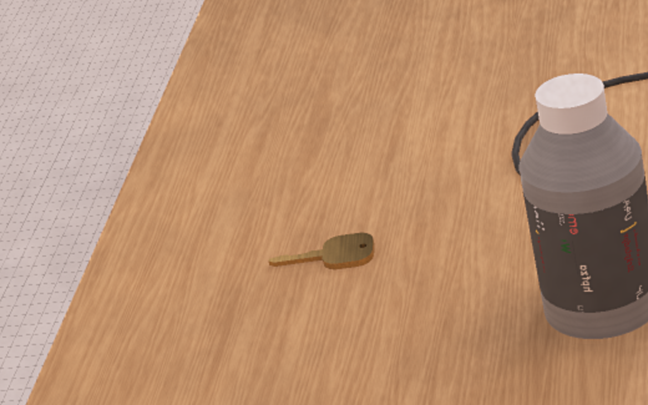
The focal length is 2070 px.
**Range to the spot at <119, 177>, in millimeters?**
roughly 2792 mm

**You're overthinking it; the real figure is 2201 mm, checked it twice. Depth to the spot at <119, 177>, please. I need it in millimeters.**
2201 mm

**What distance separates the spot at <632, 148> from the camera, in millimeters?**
roughly 716 mm

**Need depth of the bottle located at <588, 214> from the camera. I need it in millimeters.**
roughly 712 mm

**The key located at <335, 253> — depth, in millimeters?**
roughly 818 mm

